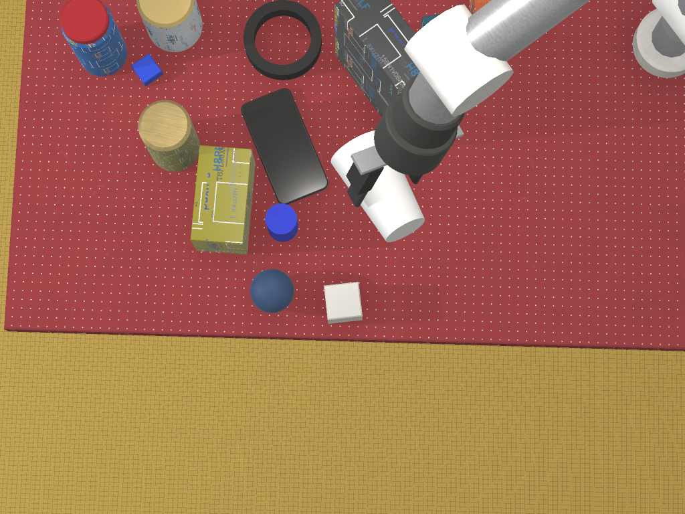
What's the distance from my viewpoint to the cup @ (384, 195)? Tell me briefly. 1.5m.
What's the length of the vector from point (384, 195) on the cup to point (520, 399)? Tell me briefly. Roughly 1.15m in a straight line.
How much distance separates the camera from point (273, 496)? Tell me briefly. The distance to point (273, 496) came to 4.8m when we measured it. 4.8m, as you mentioned.
